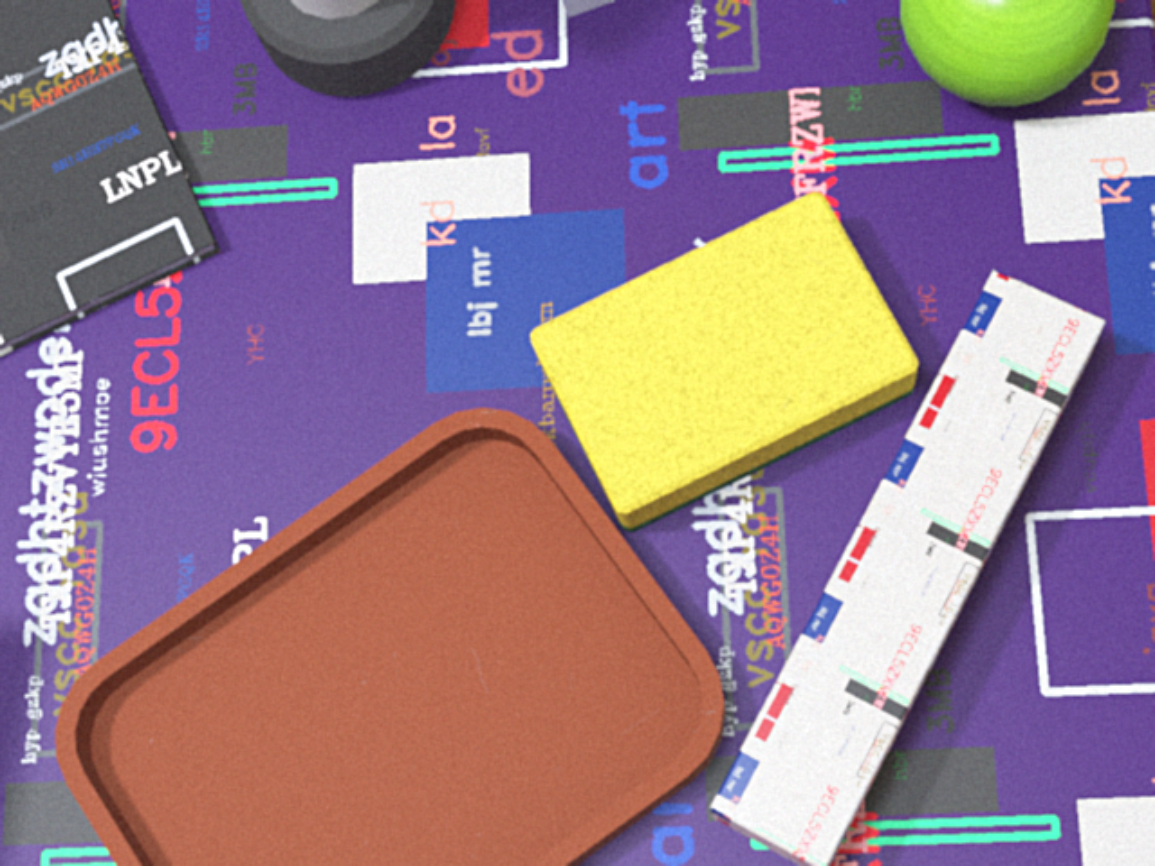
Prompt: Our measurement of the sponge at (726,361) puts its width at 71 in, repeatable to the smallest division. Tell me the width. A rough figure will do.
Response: 71 in can't be right. It looks like about 3 in.

